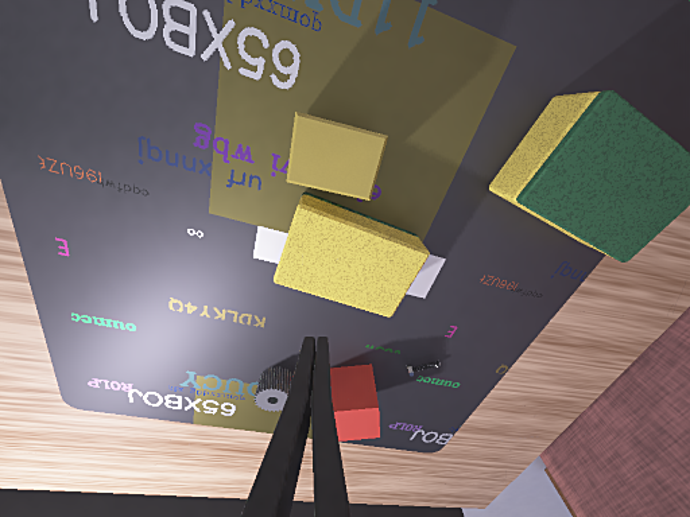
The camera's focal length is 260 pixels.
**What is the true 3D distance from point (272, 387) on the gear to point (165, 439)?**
185 millimetres

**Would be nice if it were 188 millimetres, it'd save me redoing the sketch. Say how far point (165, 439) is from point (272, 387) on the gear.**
185 millimetres

